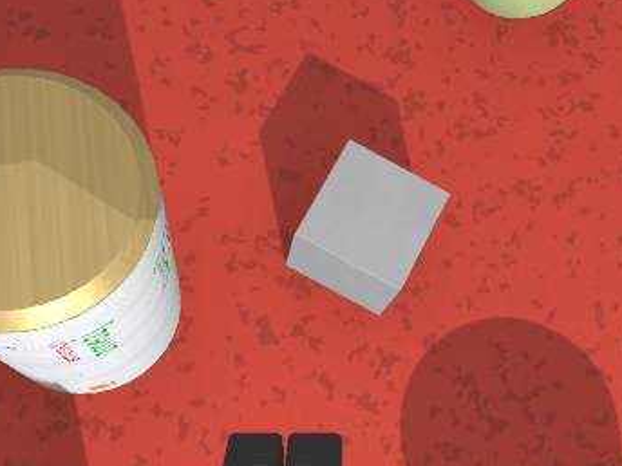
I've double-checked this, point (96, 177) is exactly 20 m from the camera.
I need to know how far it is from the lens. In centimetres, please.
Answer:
That 20 m doesn't fit this picture. I'd estimate 20 cm.
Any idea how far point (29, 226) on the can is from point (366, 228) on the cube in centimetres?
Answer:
Just about 13 cm.
